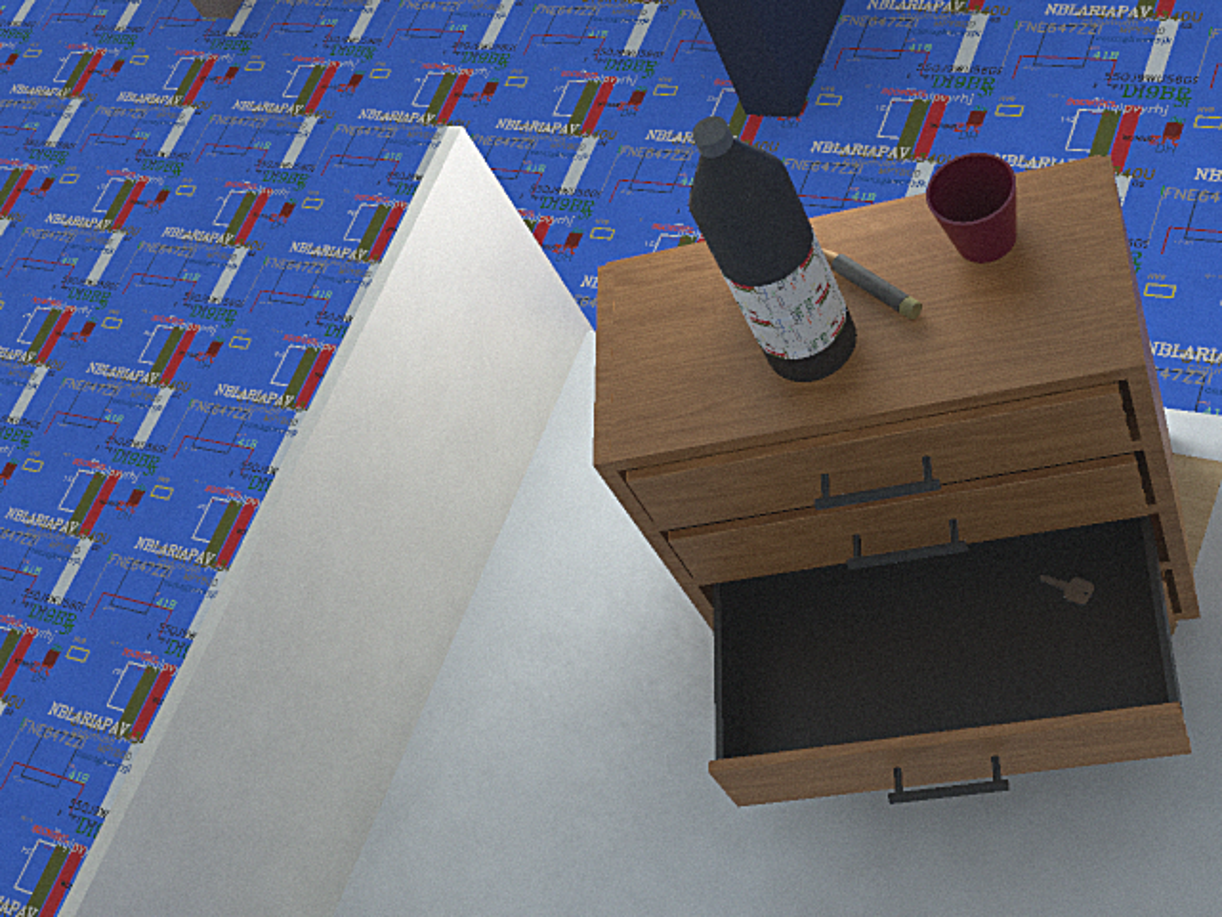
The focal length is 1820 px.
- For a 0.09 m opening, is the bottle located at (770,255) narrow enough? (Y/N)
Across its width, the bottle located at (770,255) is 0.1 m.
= N
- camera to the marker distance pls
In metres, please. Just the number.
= 1.97
